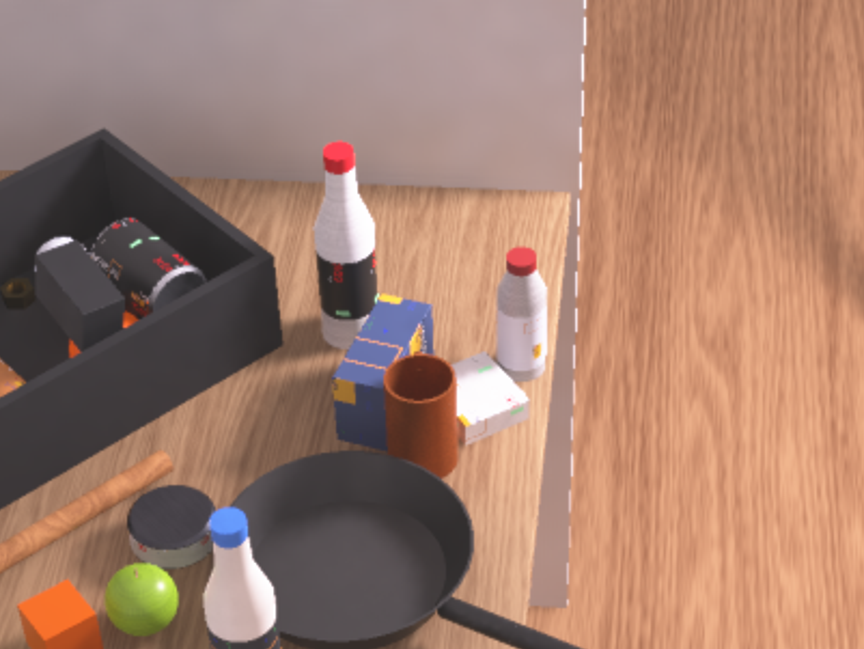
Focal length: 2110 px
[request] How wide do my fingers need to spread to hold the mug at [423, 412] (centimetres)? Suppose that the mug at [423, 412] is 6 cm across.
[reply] 6 cm.
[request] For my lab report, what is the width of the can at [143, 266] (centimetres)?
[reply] 6 cm.
